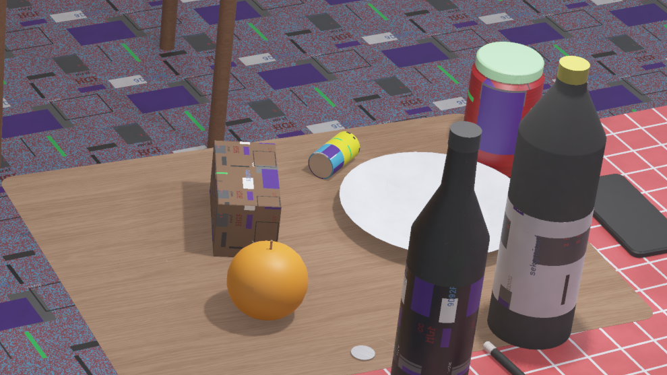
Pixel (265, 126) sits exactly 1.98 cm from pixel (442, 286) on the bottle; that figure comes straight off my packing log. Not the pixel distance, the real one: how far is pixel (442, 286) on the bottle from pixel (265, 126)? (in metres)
It looks closer to 1.98 meters, so I'd double-check that 1.98 cm.
